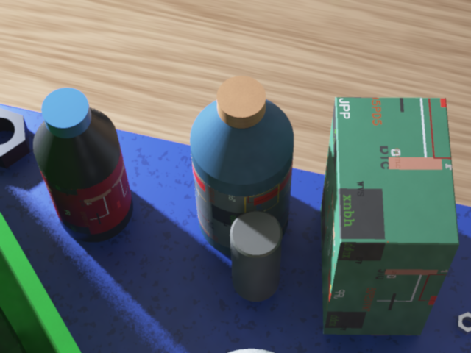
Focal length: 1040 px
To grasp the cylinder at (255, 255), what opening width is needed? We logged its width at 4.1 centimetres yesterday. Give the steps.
Real size ≈ 4.1 cm (as stated)
So the width is 4.1 cm.
